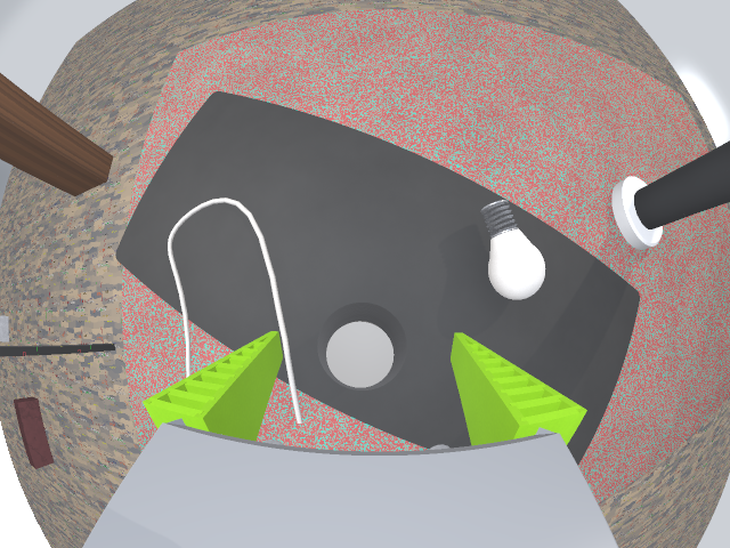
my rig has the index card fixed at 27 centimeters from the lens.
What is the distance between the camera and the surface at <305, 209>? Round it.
25 centimeters
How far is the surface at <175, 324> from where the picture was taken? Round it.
23 centimeters
